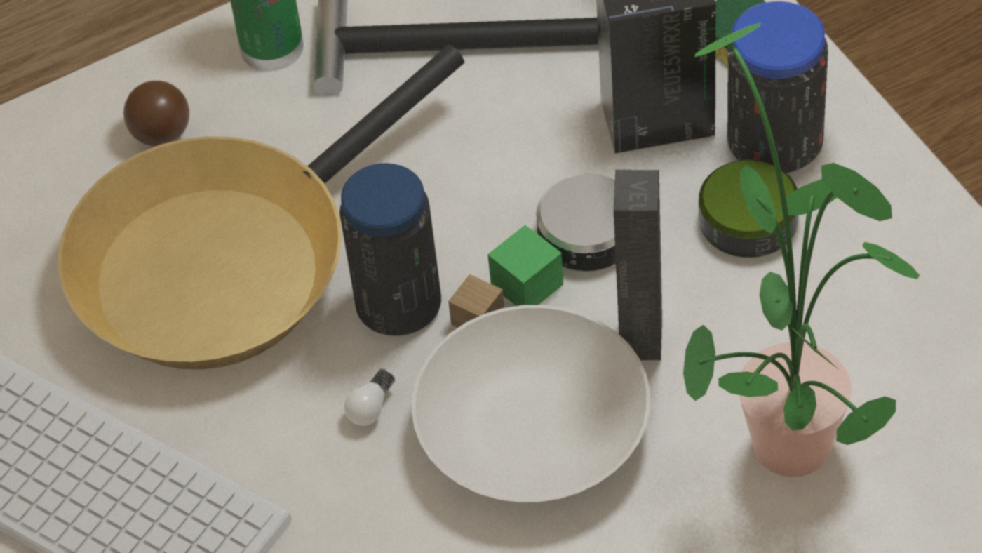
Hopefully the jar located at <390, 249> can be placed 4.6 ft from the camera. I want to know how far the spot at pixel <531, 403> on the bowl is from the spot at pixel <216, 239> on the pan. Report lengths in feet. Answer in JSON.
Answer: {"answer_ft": 1.1}
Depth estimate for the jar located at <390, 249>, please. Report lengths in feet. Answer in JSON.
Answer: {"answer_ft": 7.2}
